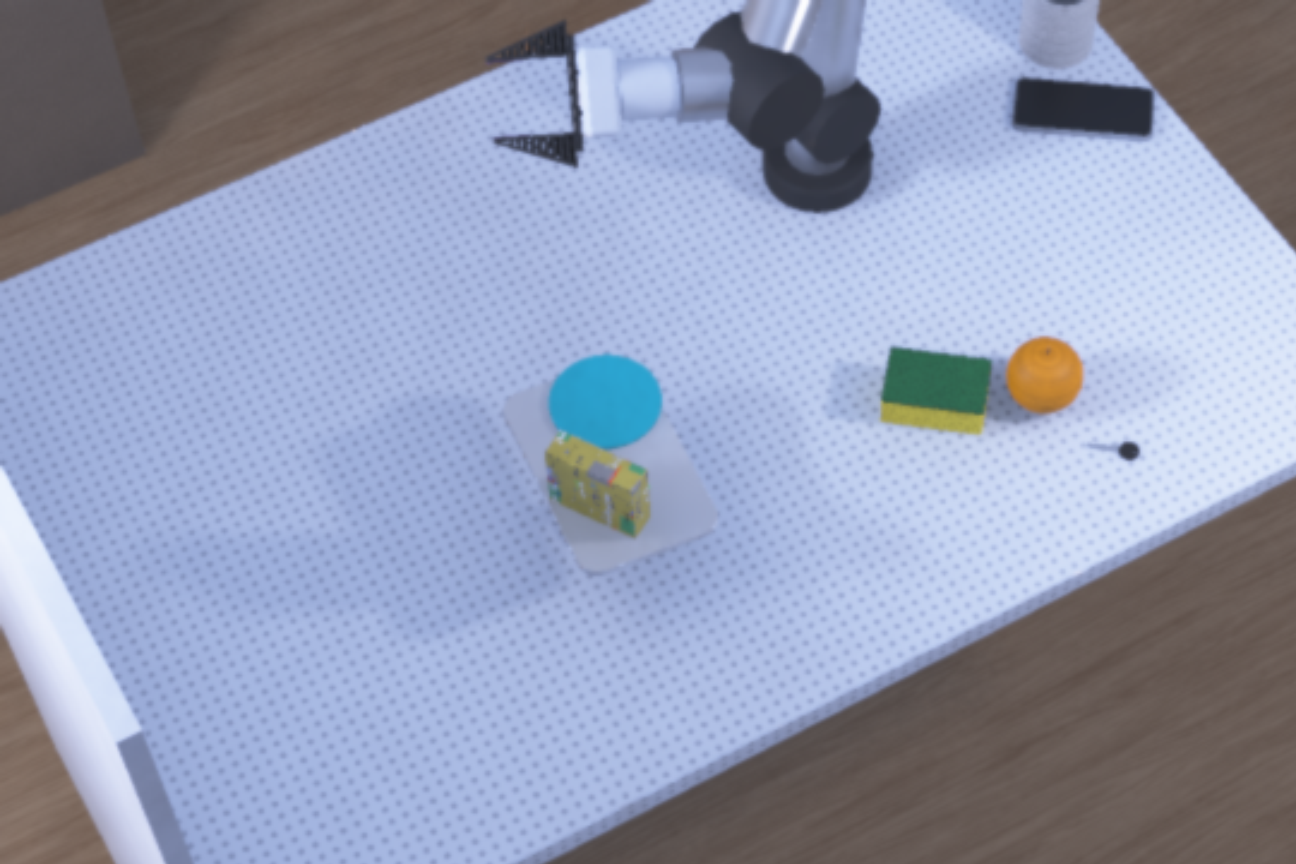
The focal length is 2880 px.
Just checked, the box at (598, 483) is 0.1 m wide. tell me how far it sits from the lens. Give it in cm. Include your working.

Physical span = 10.0 cm (given)
Edges: (545, 459), (649, 508)
Apparent span = sqrt((649 - 545)^2 + (508 - 459)^2) = 115 px
Depth = focal length * physical span / apparent span = 2880 * 10.0 / 115 = 250.4 cm
